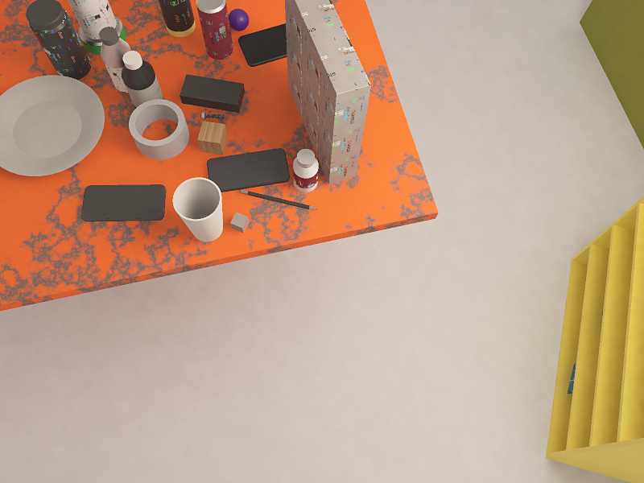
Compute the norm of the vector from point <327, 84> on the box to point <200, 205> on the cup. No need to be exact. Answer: about 31 cm
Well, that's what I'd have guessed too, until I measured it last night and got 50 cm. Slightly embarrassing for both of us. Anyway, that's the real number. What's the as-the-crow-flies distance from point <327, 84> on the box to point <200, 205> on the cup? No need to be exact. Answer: 50 cm
